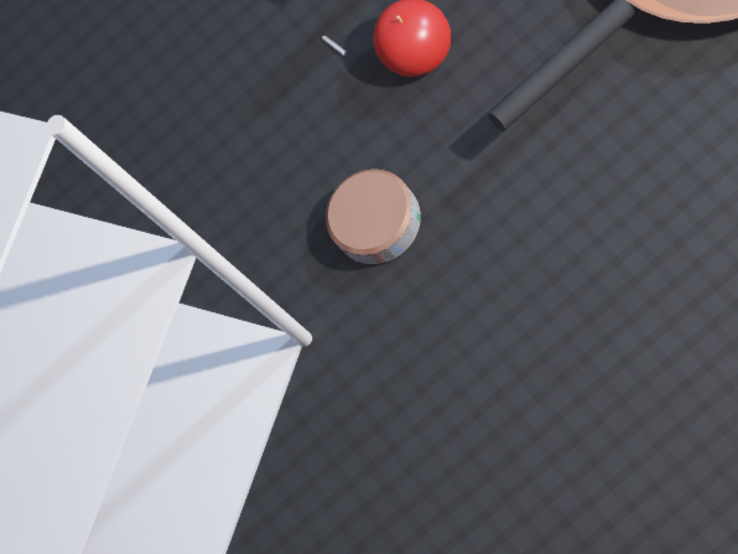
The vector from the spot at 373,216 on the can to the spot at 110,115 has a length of 0.33 m.
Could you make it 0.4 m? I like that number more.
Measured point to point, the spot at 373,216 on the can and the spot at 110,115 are 0.33 m apart.
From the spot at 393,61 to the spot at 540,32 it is 0.14 m.
